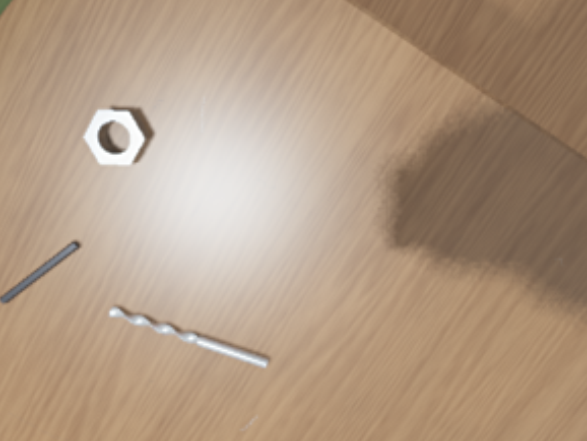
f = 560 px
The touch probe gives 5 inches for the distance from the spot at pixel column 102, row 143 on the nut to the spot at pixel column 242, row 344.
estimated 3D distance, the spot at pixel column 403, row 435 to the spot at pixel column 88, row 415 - 7 inches.
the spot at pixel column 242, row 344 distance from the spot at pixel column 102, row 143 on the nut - 5 inches.
